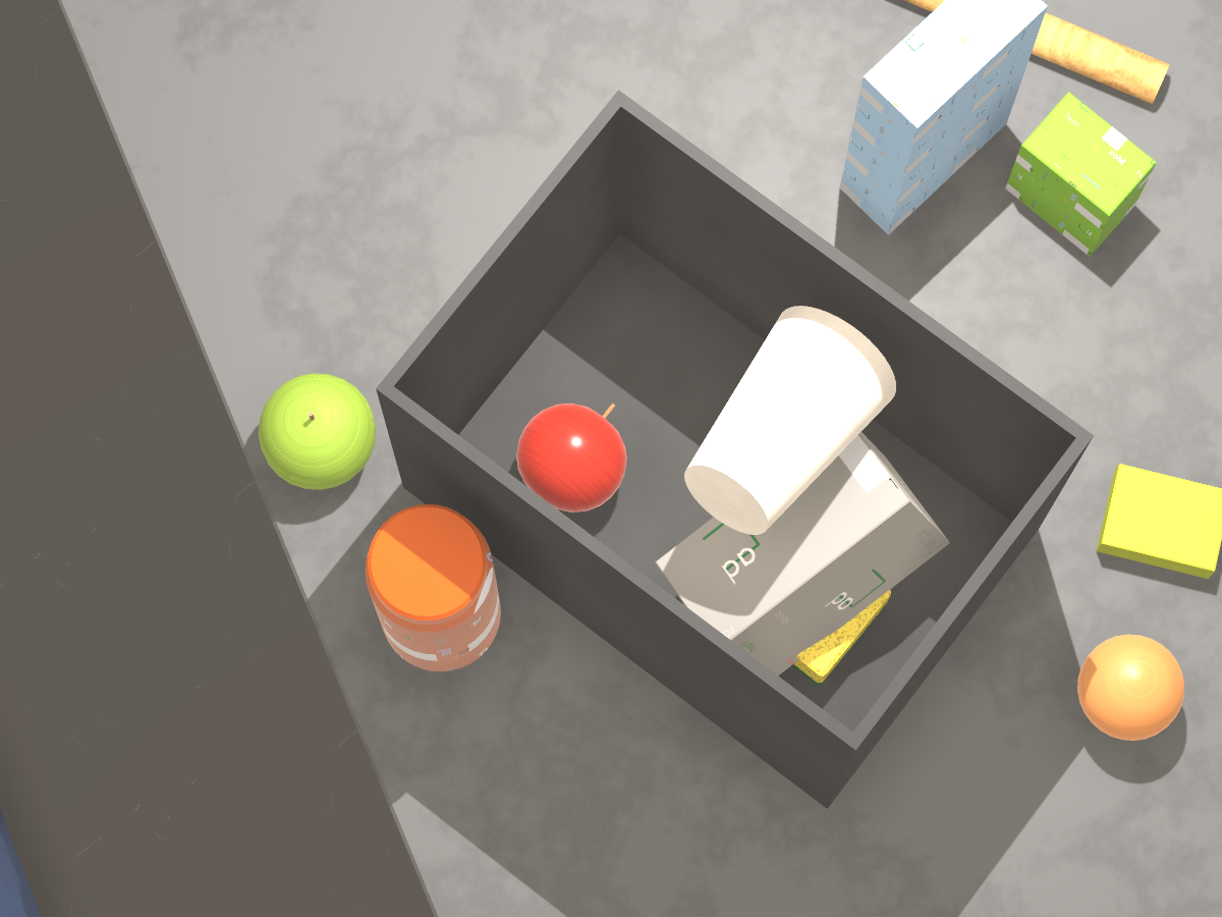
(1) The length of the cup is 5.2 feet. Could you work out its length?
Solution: 5.2 feet can't be right. It looks like about 0.4 feet.
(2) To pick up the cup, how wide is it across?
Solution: about 0.2 feet
